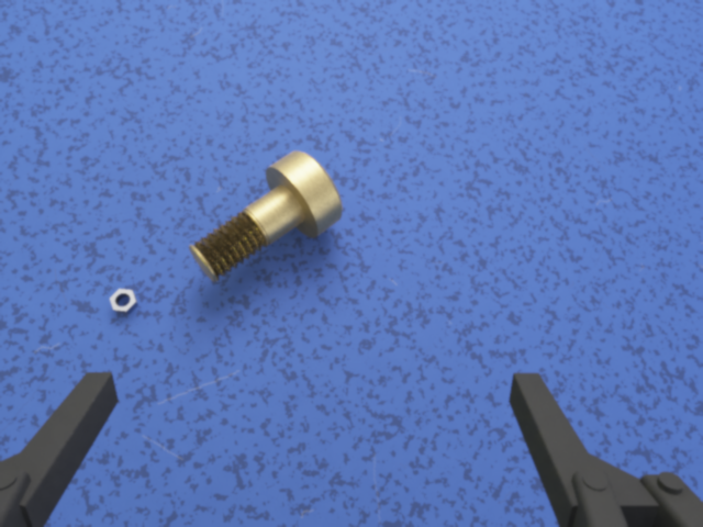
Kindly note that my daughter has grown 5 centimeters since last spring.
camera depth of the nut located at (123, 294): 24 centimeters.
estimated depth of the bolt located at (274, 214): 23 centimeters.
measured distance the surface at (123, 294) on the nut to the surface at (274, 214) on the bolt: 8 centimeters.
